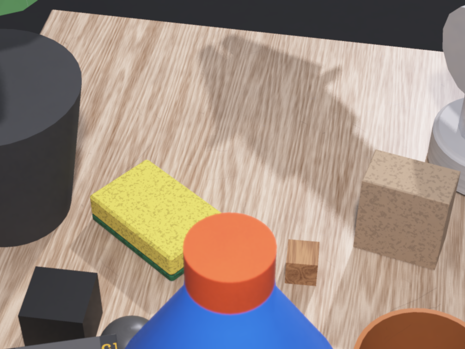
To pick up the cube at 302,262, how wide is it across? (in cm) About 2.2 centimeters across.
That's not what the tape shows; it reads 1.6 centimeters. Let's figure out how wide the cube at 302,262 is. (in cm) That's given as 1.6 centimeters.
